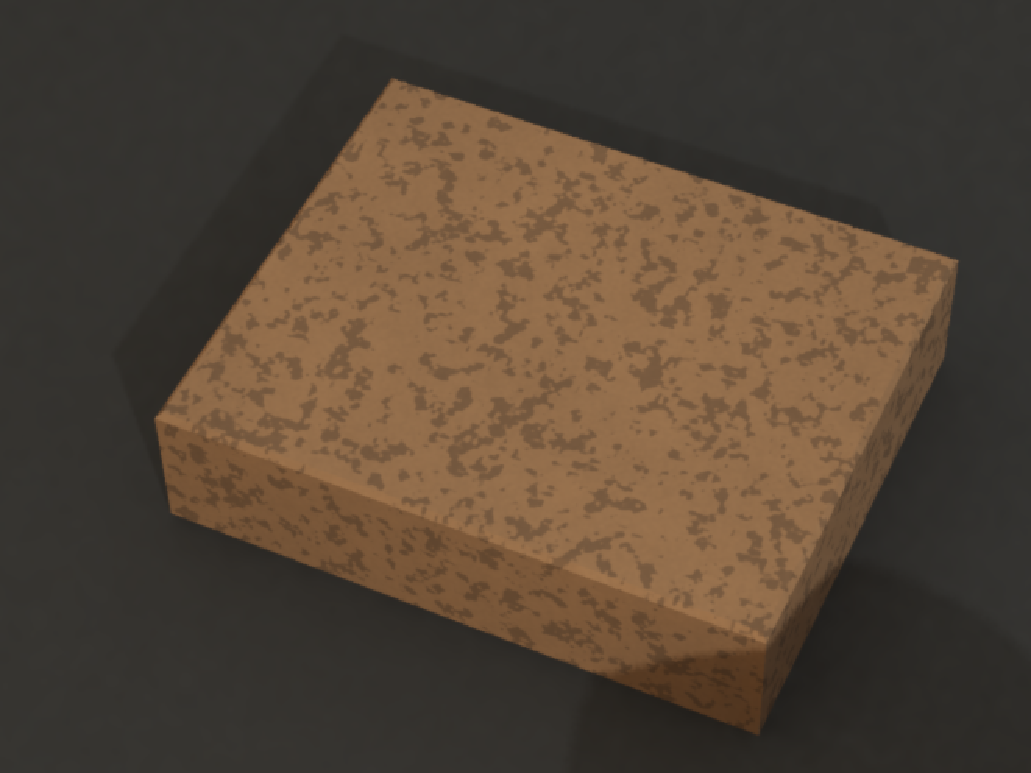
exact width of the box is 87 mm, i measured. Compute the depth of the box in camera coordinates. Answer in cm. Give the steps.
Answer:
Real size = 8.7 cm (your figure)
Endpoints: (257, 271), (871, 503)
Size in pixels = sqrt((871 - 257)^2 + (503 - 271)^2) = 656 px
Focal length: about 2970 px
Distance from the camera = focal length * real size / size in pixels = 2970 * 8.7 / 656 = 39.4 cm
